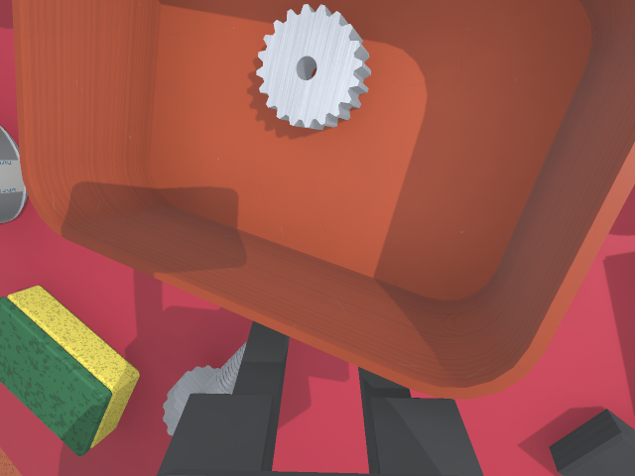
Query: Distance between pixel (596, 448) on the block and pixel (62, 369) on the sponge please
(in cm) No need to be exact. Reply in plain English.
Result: Measured point to point, pixel (596, 448) on the block and pixel (62, 369) on the sponge are 26 cm apart.
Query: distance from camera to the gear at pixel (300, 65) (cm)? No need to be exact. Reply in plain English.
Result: Relative to the camera, the gear at pixel (300, 65) sits at a depth of 12 cm.
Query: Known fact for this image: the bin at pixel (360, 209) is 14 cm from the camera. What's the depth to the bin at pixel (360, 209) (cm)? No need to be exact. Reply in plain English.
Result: The bin at pixel (360, 209) has a depth from the camera of 14 cm.
